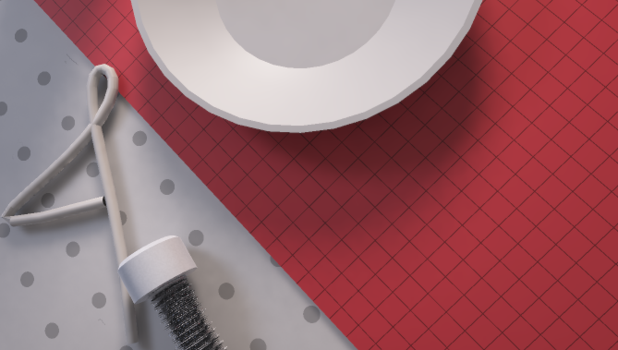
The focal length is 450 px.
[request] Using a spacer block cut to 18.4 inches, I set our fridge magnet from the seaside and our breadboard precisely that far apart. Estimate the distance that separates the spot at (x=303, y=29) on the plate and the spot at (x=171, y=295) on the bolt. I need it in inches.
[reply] roughly 5.4 inches
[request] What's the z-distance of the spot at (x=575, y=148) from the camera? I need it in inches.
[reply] roughly 8 inches
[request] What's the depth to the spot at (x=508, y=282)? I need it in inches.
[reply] roughly 7.9 inches
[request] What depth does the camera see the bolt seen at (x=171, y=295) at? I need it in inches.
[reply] roughly 7.6 inches
